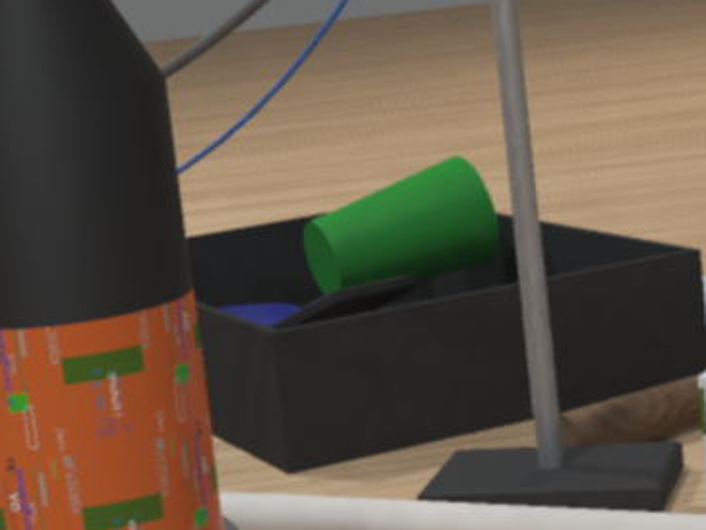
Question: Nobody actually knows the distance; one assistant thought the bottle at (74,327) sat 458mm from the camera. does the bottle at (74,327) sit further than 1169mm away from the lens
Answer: No

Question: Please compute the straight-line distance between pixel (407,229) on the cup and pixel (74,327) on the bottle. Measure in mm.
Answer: About 620mm

